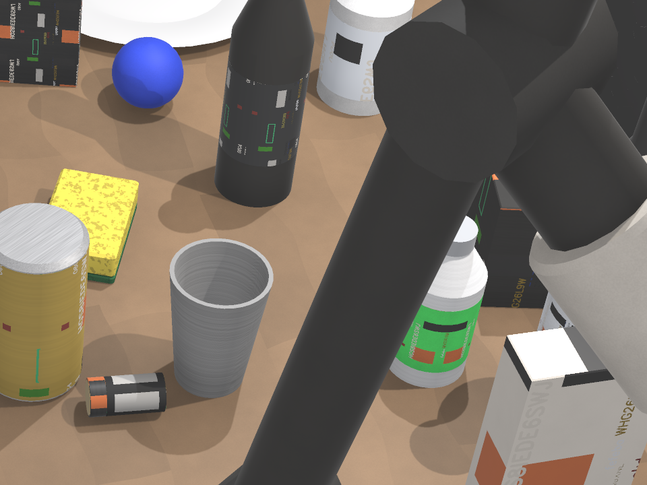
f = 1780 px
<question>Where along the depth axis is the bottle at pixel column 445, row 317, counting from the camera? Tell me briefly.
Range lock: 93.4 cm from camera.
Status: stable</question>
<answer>Using the given value, 93.4 cm.</answer>
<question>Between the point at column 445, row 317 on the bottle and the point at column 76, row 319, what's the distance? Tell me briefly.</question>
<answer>19.2 cm</answer>
